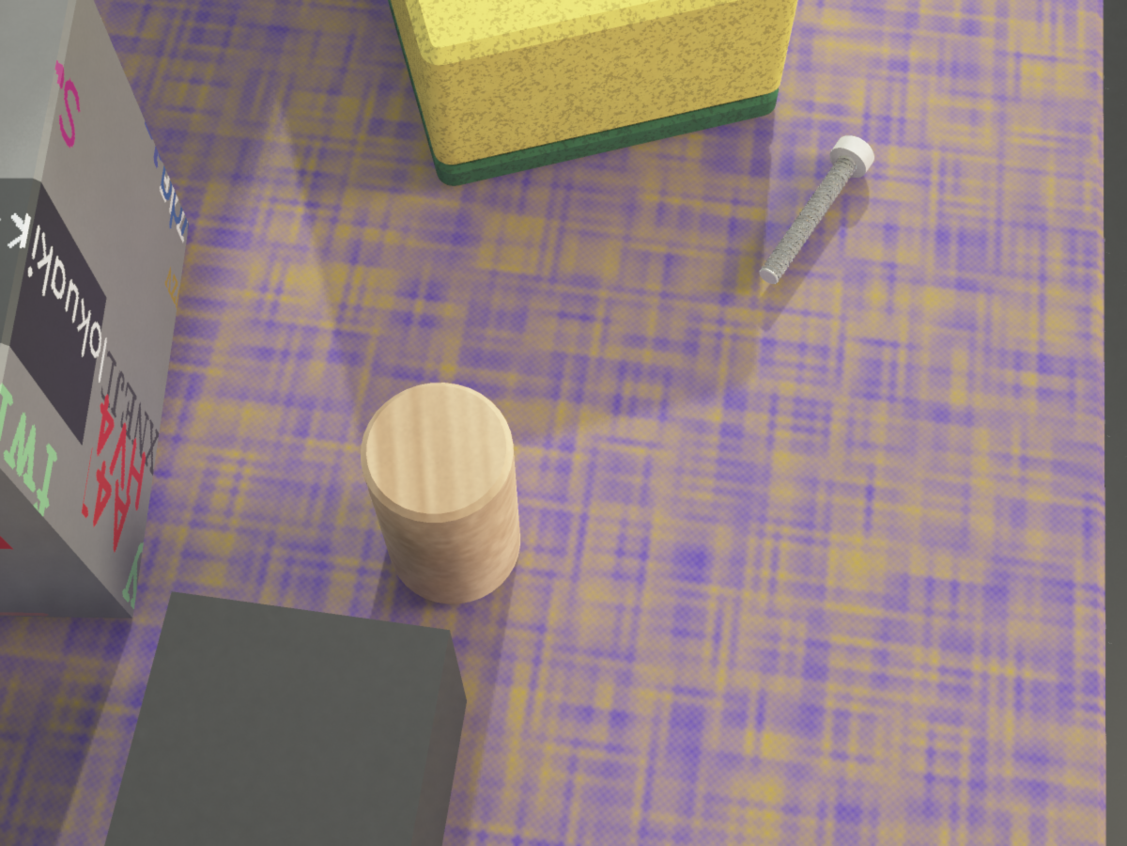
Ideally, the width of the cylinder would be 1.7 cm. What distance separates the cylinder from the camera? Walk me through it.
True span ≈ 2.1 cm
Edge pixels: (377, 514), (515, 471)
Apparent span = √((515 - 377)² + (514 - 471)²) = 145 px
Focal length ≈ 1490 px
Depth = focal length · true span / apparent span = 1490 · 2.1 / 145 = 21.6 cm
